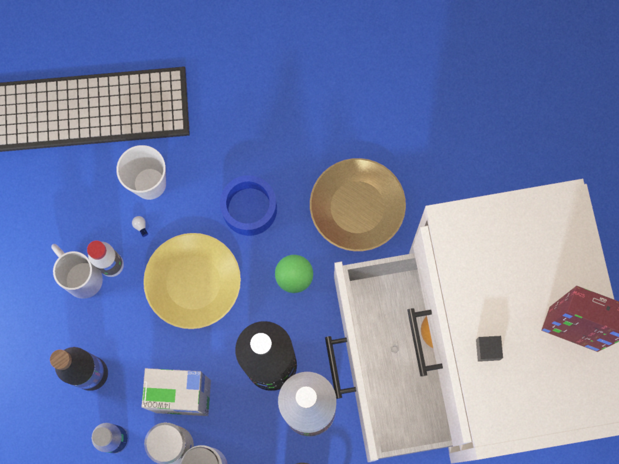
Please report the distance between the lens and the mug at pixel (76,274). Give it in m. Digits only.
1.95
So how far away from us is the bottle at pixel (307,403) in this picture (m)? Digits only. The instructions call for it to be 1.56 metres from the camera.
1.59
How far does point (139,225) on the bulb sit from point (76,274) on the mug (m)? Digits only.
0.14
